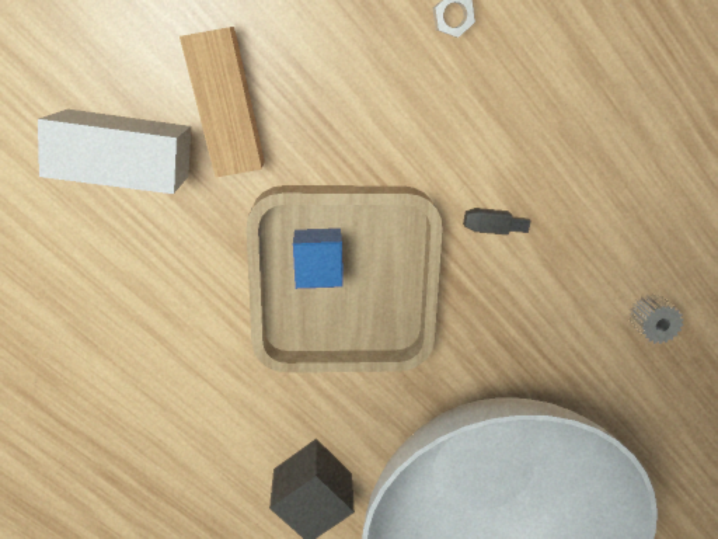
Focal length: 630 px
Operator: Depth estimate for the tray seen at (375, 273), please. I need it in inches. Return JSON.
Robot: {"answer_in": 15.3}
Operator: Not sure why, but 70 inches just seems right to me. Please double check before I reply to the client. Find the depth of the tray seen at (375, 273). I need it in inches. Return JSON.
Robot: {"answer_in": 15.3}
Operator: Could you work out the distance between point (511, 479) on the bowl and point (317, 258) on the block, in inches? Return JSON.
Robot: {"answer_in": 8.9}
